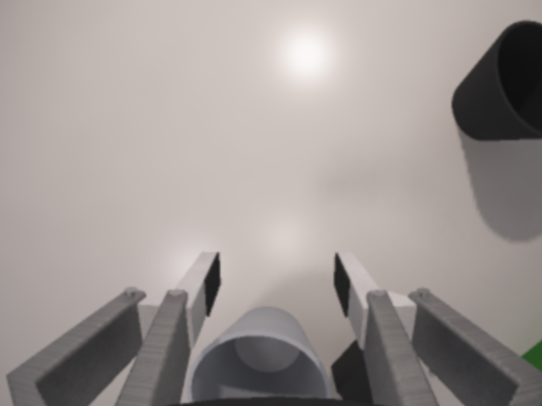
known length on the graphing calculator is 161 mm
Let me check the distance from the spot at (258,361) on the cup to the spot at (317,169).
172 mm
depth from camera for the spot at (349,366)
281 mm
